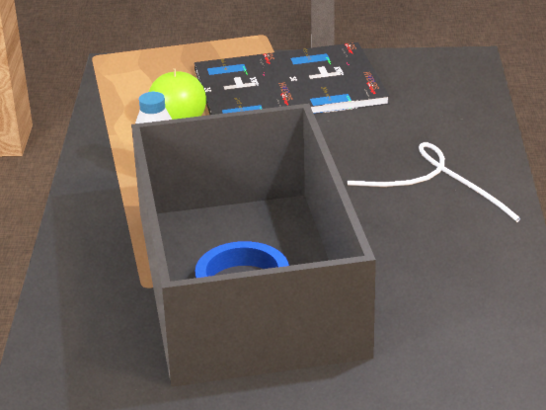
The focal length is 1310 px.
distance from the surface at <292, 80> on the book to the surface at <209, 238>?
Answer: 1.2 ft
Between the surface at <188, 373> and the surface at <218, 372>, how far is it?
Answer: 0.1 ft
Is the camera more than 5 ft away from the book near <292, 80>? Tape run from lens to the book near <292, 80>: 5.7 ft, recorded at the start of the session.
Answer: yes
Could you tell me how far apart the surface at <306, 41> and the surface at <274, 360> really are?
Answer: 7.6 ft
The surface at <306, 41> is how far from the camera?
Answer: 11.5 ft
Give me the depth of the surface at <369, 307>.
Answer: 4.1 ft
